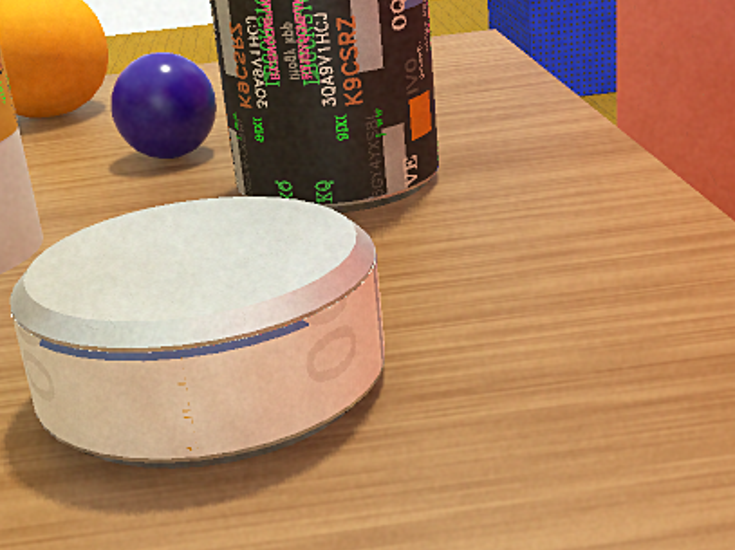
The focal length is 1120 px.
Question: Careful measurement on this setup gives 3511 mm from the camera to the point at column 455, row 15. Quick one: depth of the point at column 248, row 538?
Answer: 167 mm.

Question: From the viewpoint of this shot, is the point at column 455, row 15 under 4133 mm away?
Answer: yes

